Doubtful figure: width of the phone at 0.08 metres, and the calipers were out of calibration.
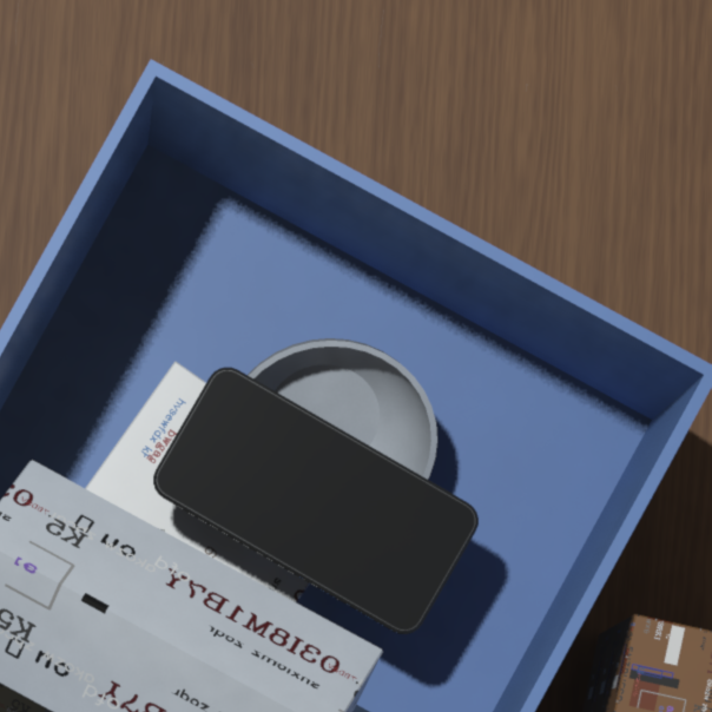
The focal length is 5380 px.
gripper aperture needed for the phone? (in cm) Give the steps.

Depth: about 260.4 cm
Opposite edges: (278, 565), (352, 436)
Size in the image = sqrt((352 - 278)^2 + (565 - 436)^2) = 149 px
True size = depth * size in the image / focal length = 260.4 * 149 / 5380 = 7.2 cm
